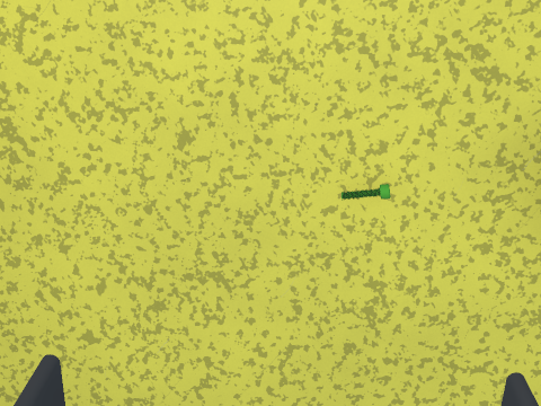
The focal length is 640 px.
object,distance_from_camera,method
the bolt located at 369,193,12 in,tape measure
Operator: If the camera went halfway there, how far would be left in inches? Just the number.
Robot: 6
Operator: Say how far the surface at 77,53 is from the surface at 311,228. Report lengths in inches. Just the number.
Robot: 6
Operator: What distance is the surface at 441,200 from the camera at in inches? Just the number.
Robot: 12
